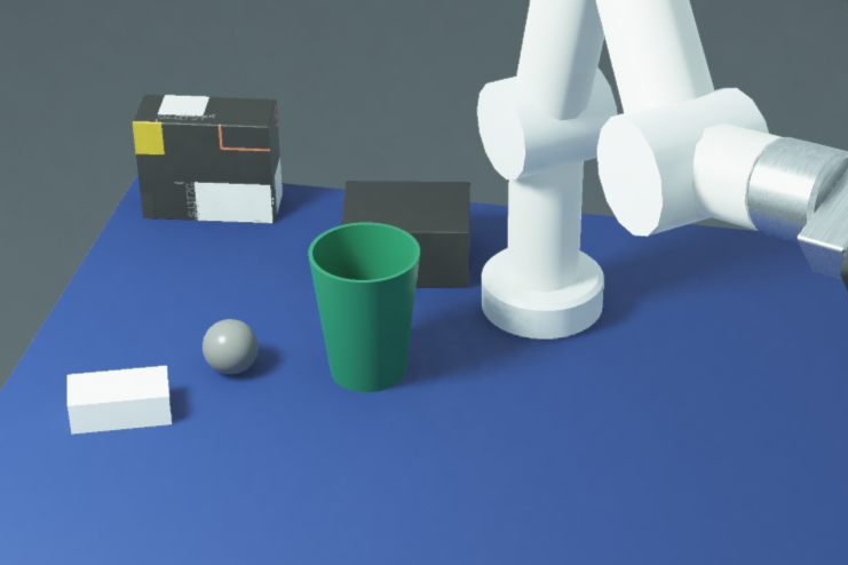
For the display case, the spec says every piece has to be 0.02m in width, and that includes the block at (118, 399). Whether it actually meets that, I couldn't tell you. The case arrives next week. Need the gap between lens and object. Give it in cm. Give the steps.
Physical size ≈ 4.6 cm
Endpoints: (115, 370), (121, 428)
Size in the image = √((121 - 115)² + (428 - 370)²) = 58 px
Focal length ≈ 1990 px
Distance = focal length · physical size / size in the image = 1990 · 4.6 / 58 = 157.8 cm
